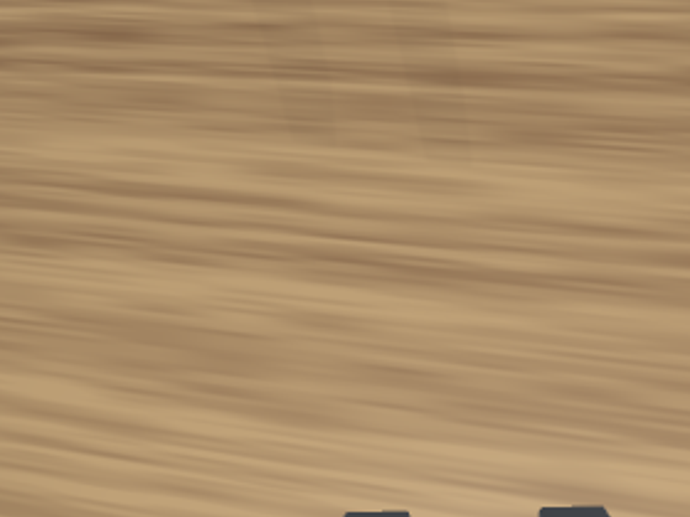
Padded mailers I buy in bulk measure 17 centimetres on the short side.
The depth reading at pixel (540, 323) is 22.1 centimetres.
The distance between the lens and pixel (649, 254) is 22.3 centimetres.
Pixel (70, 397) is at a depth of 23.9 centimetres.
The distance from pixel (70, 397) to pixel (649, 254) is 12.6 centimetres.
